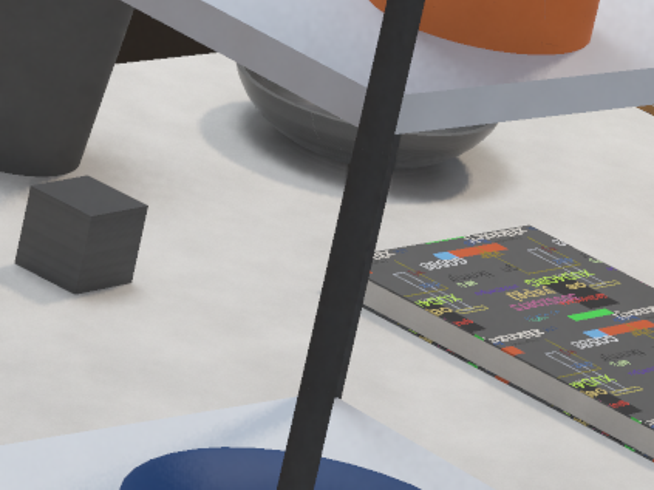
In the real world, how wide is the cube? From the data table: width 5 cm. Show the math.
Actual span = 5.0 cm (from the question)
There's nothing to calculate: the width is 5.0 cm.
